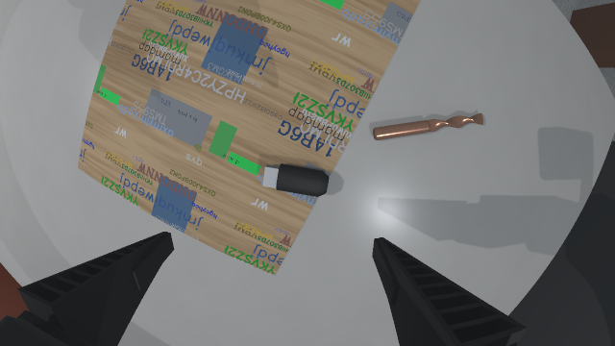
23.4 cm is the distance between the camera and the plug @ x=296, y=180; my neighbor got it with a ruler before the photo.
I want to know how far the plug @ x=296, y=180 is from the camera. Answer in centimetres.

23.4

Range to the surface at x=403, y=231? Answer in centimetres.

27

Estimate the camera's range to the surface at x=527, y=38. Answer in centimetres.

21

